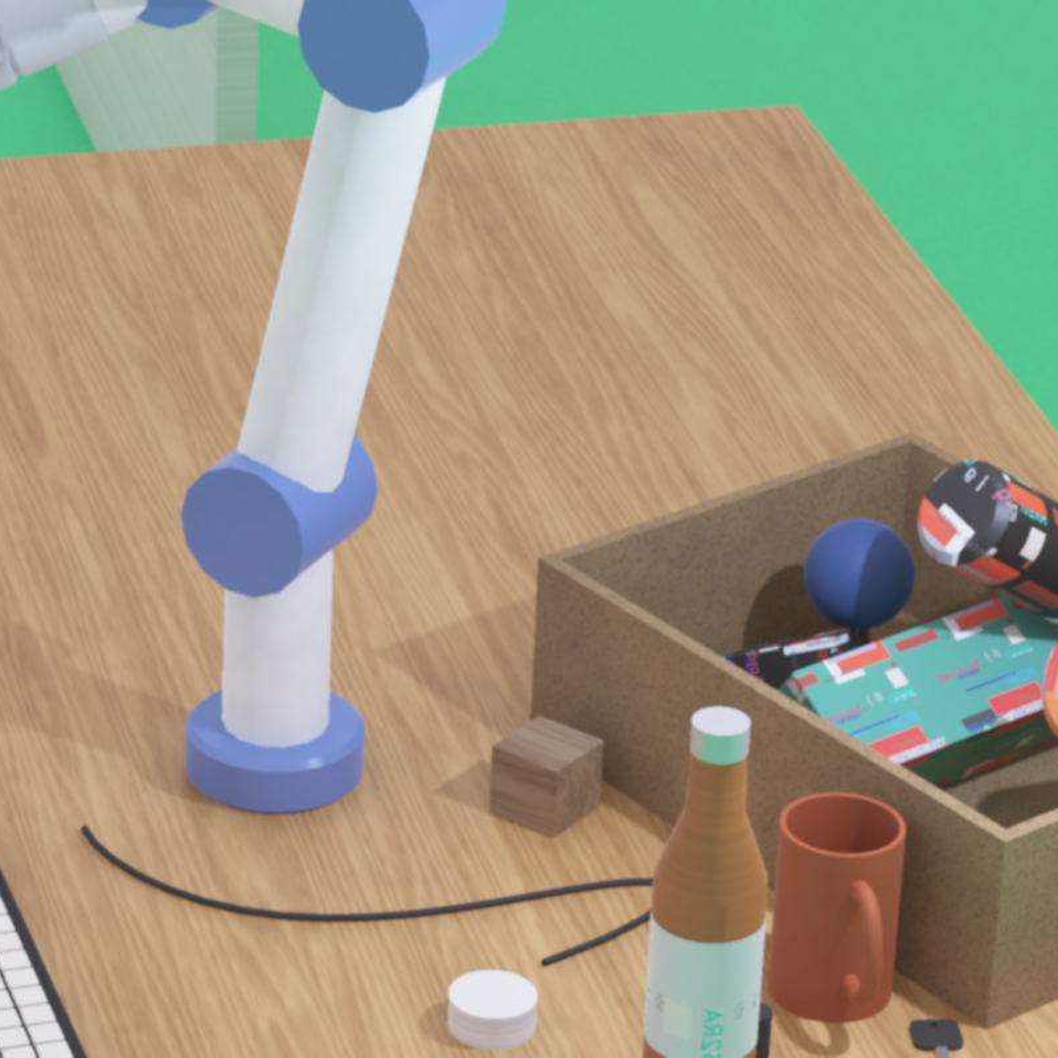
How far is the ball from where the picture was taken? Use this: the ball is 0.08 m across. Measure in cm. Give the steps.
Real size = 8.0 cm, as given
Endpoints: (804, 573), (914, 573)
Apparent size = 914 - 804 = 110 px
Focal length ~ 5100 px
Depth = focal length * real size / apparent size = 5100 * 8.0 / 110 = 370.9 cm
